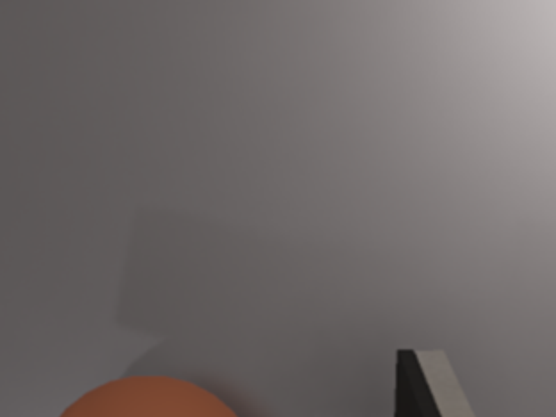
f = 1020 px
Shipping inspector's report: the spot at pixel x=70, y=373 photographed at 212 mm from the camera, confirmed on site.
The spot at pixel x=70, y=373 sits 212 mm from the camera.
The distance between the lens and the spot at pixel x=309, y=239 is 212 mm.
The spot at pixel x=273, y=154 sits 216 mm from the camera.
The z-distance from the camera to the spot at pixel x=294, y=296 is 210 mm.
